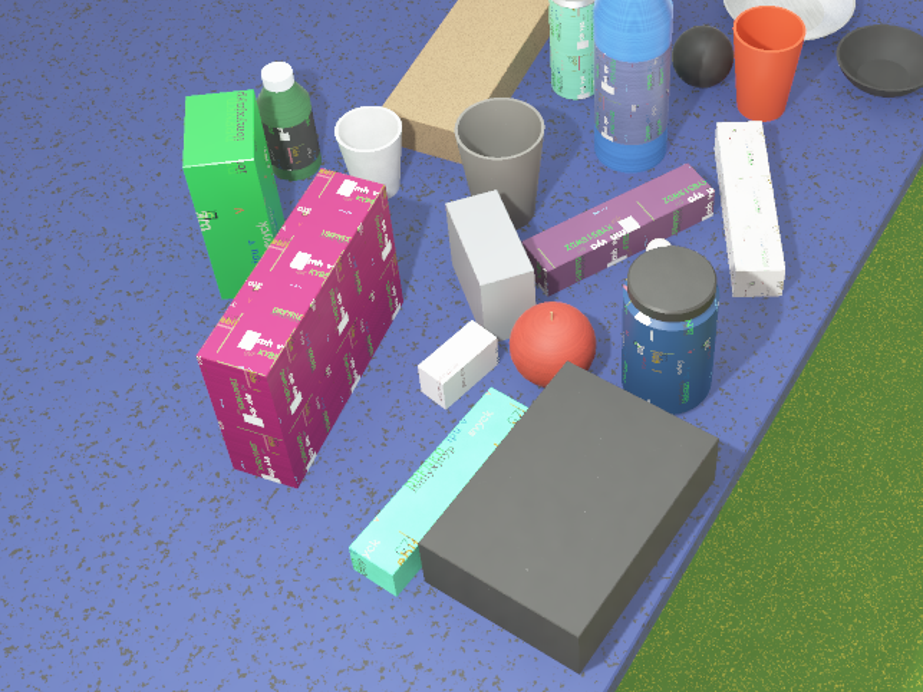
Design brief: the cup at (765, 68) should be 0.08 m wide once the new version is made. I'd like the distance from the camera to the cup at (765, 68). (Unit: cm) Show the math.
Real size ≈ 6.3 cm
Opposite edges: (735, 63), (797, 63)
Size in pixels = 797 - 735 = 62 px
Focal length ≈ 1490 px
Depth = focal length * real size / size in pixels = 1490 * 6.3 / 62 = 151.4 cm
